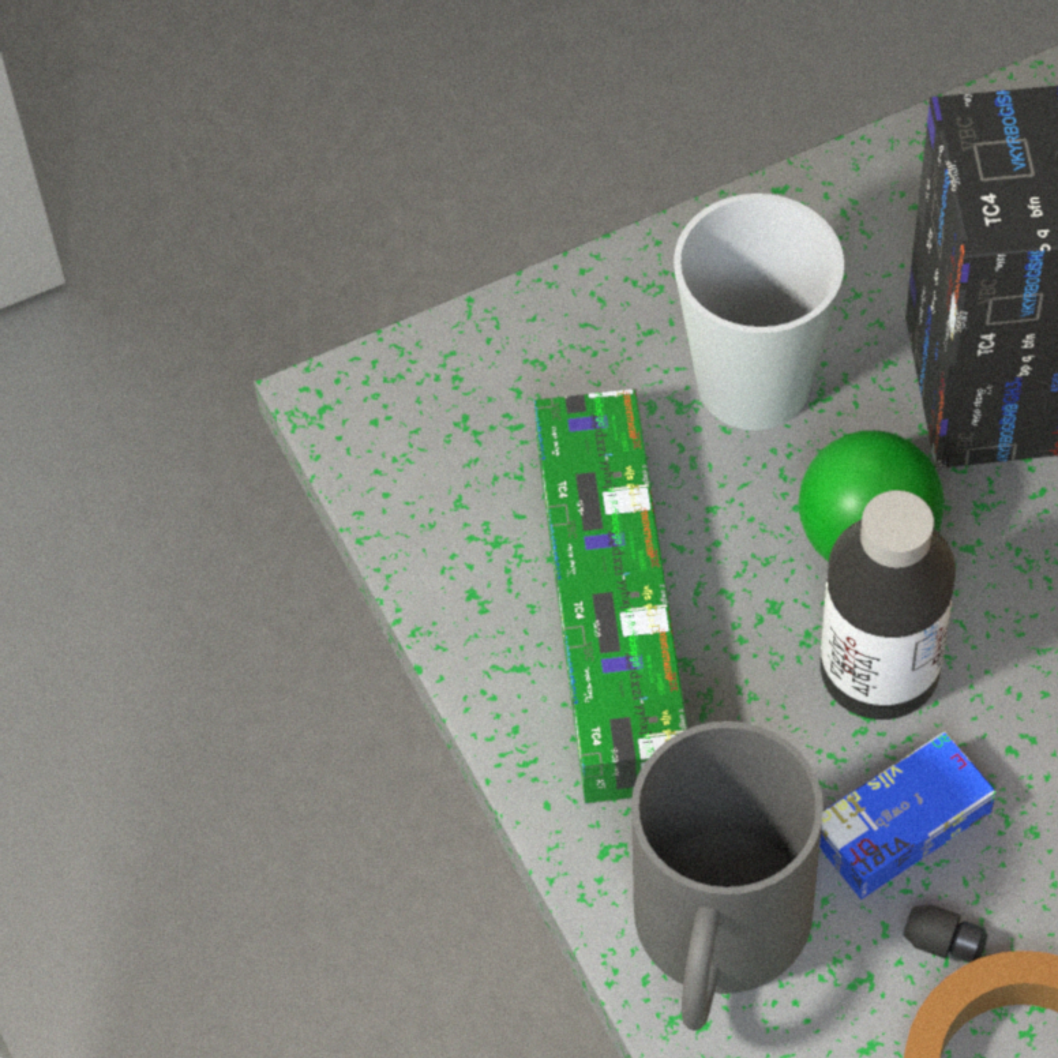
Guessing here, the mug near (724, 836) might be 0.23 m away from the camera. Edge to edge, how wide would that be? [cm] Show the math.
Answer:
Distance from the camera ≈ 131.8 cm
Endpoints: (633, 875), (815, 875)
Apparent span = 815 - 633 = 182 px
Focal length ≈ 3220 px
Actual span = distance from the camera * apparent span / focal length = 131.8 * 182 / 3220 = 7.4 cm
